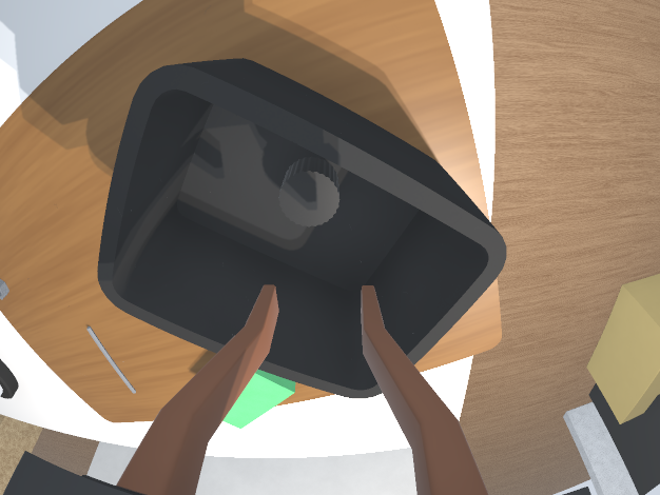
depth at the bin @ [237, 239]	0.186m
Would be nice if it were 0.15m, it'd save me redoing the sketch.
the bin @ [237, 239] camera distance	0.186m
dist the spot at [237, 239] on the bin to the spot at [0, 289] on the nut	0.236m
